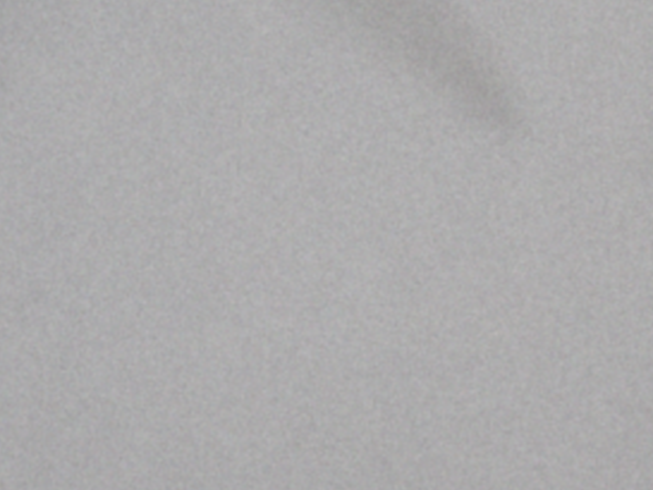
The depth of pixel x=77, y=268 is 26 centimeters.
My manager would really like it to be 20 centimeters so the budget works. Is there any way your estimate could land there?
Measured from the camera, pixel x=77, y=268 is 26 centimeters away.
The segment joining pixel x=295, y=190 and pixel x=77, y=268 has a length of 5 centimeters.
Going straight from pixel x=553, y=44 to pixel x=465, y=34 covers 2 centimeters.
